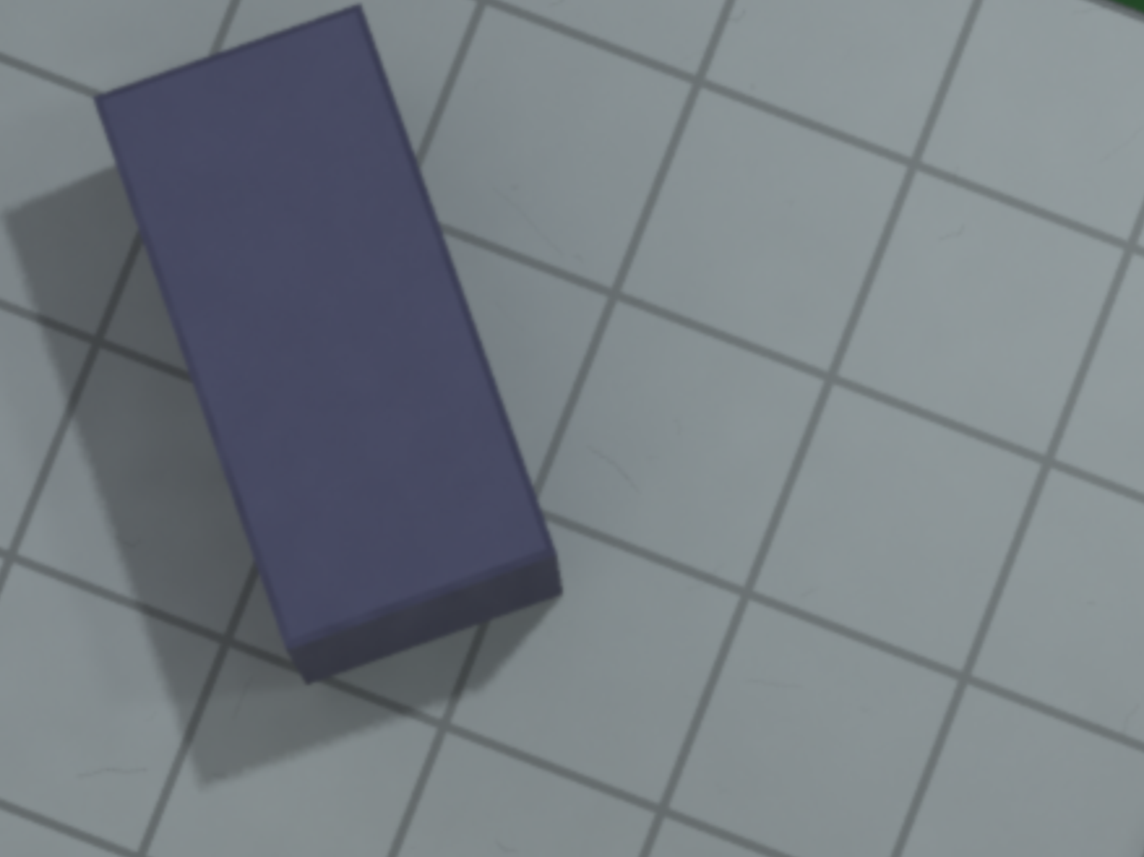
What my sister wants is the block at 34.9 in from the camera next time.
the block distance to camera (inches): 43.9
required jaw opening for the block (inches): 1.7
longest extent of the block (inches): 4
